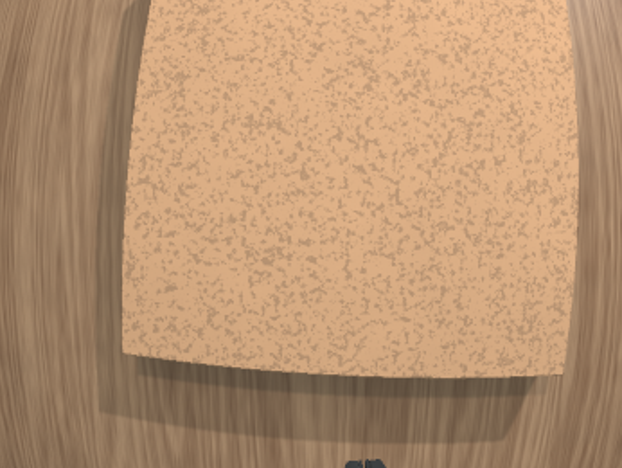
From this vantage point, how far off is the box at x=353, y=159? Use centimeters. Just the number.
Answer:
22
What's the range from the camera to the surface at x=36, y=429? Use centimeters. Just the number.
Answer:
25.8
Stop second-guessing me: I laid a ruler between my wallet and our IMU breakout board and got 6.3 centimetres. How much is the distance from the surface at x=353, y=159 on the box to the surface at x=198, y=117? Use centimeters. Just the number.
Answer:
8.2
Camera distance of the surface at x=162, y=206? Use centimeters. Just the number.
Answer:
22.5
